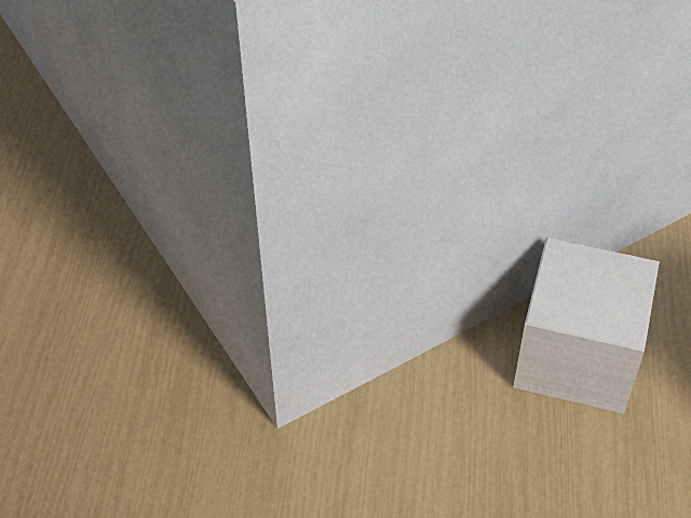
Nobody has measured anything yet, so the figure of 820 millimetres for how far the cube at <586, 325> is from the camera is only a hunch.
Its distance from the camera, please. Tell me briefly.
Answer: Its depth is about 470 millimetres.
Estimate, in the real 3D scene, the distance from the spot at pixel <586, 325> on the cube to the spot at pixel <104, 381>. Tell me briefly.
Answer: ~203 millimetres
